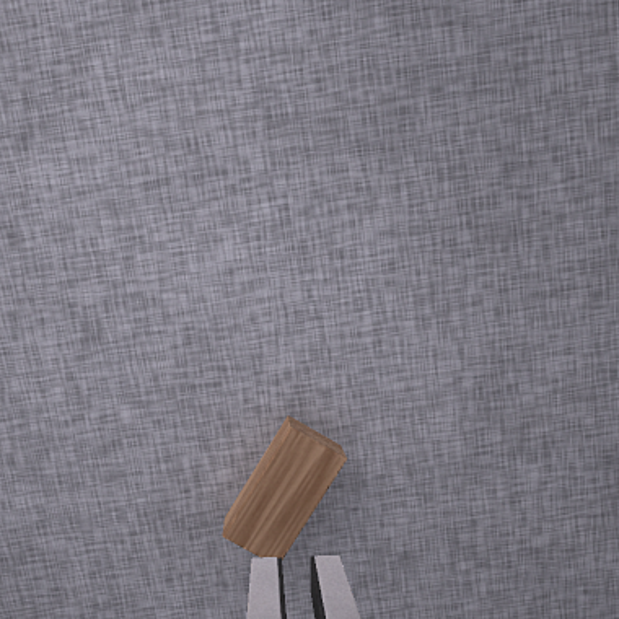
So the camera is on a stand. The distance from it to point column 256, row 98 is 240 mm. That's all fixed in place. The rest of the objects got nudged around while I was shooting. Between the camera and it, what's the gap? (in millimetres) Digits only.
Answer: 240
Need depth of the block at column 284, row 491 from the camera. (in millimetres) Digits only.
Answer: 233
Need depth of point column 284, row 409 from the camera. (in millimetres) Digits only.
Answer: 252
